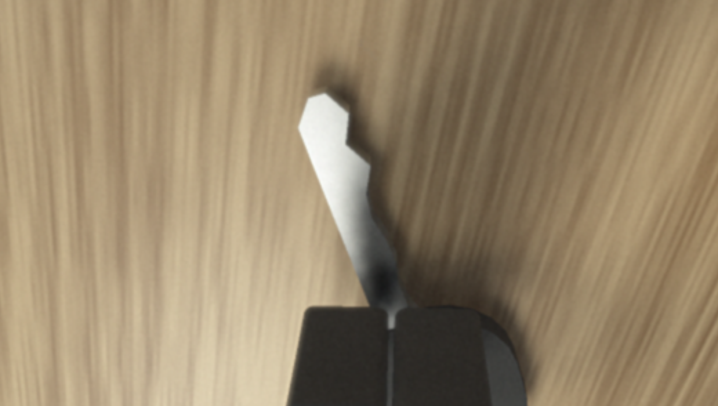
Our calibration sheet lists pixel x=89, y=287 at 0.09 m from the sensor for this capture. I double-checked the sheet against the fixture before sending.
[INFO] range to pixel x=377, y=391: 0.06 m
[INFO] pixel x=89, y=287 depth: 0.09 m
